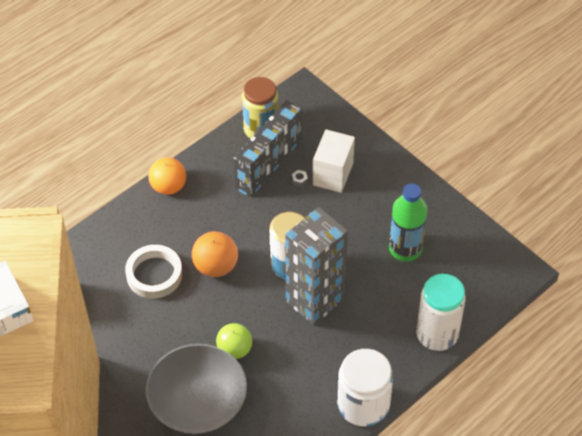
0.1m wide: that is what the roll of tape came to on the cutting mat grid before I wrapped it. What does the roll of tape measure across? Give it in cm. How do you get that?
Physical size = 10.0 cm, as given
Answer: 10.0 cm
